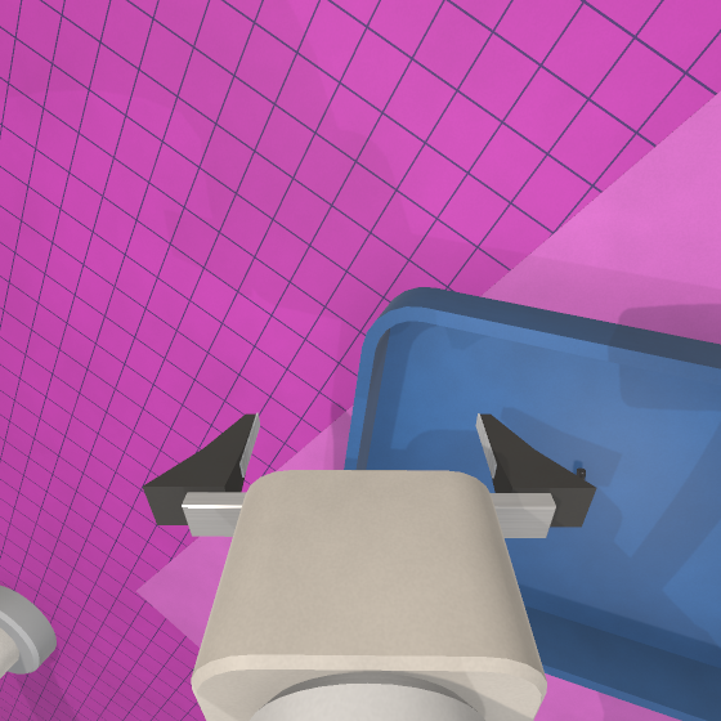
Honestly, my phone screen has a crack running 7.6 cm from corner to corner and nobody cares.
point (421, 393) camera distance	22 cm.
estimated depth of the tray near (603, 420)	20 cm.
